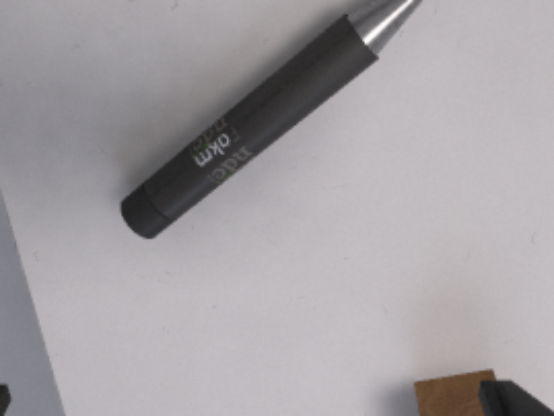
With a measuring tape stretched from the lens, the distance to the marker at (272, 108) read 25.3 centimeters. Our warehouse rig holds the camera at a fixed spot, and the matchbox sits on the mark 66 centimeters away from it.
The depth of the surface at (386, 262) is 30.6 centimeters.
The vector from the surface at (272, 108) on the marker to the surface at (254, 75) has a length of 2.2 centimeters.
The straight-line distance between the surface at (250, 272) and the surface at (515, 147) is 12.6 centimeters.
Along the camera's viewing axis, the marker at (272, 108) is 25.3 centimeters out.
